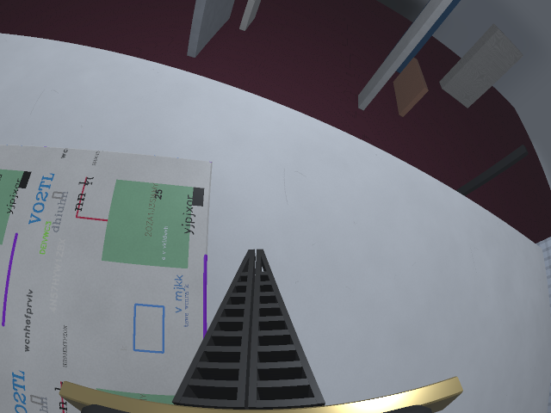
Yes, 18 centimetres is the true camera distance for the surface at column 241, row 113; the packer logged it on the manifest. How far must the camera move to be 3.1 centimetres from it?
Going by the figure you gave, it's 14.9 centimetres.

